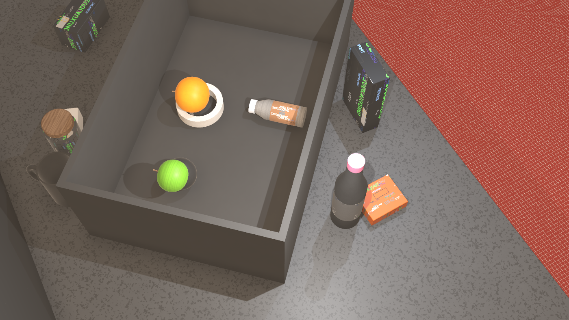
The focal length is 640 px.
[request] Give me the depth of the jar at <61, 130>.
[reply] 1232 mm.
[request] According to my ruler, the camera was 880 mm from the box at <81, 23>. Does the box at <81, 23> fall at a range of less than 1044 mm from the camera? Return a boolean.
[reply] True
